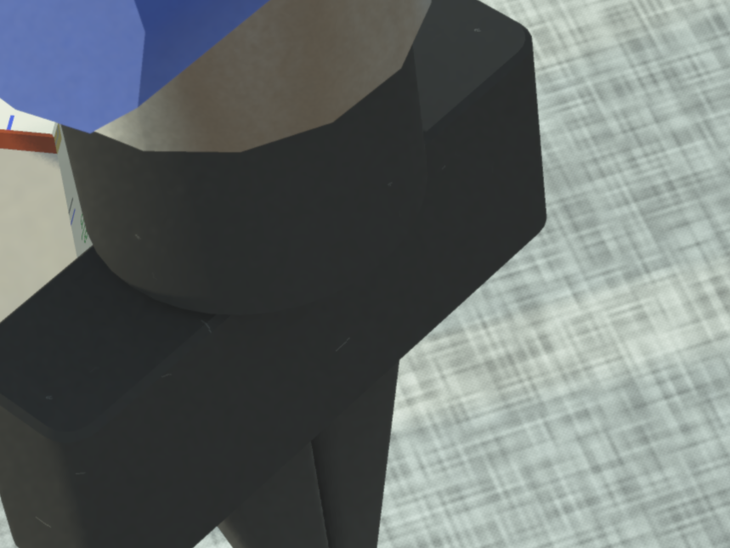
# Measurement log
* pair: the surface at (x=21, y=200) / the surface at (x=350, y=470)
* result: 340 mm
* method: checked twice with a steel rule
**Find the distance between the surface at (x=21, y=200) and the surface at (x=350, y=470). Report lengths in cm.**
34 cm

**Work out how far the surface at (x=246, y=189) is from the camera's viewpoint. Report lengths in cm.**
48.7 cm

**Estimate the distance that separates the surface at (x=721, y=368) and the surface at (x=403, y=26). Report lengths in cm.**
52.9 cm

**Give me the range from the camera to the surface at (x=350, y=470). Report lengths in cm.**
58.5 cm

